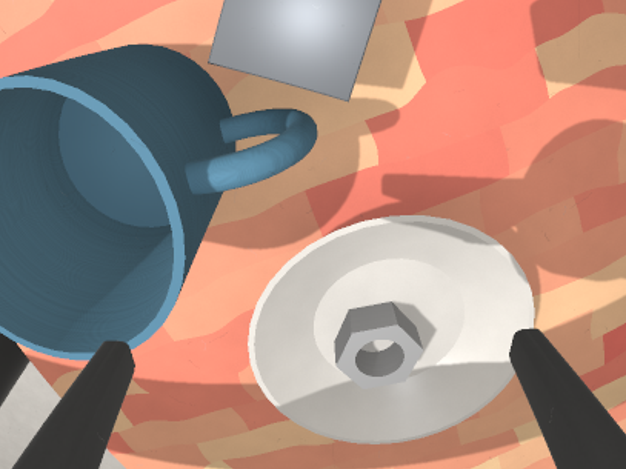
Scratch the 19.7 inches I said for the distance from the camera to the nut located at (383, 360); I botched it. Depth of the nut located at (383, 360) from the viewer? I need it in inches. 9.9
